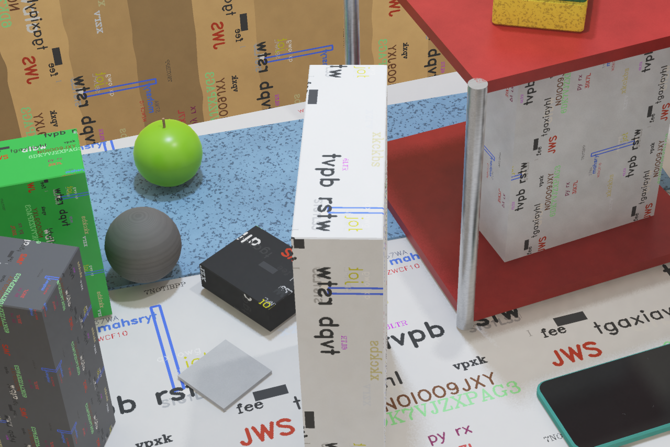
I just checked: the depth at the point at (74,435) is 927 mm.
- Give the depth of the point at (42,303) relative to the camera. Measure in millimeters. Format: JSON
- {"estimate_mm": 848}
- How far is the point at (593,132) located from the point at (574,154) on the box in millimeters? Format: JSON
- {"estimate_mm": 24}
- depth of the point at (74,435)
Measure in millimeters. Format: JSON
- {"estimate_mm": 927}
